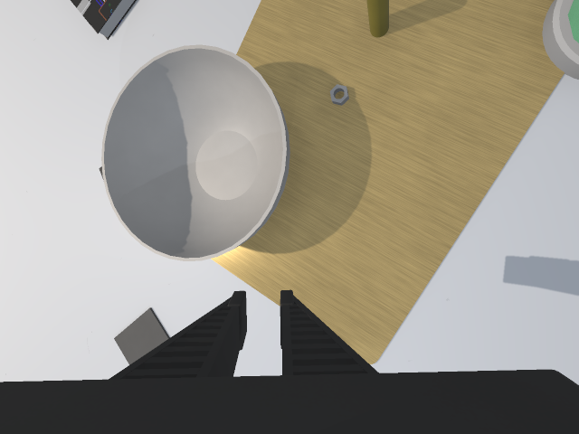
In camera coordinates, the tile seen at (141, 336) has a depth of 0.389 m.
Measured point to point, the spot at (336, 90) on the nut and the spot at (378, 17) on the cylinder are 0.068 m apart.
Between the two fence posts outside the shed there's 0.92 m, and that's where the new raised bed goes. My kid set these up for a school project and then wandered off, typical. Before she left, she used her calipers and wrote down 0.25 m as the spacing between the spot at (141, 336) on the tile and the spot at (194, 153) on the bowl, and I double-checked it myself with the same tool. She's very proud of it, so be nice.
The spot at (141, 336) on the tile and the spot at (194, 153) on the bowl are 0.25 m apart.
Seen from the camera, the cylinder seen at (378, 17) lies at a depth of 0.286 m.
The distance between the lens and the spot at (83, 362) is 0.452 m.
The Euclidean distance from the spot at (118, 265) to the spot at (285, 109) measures 0.302 m.
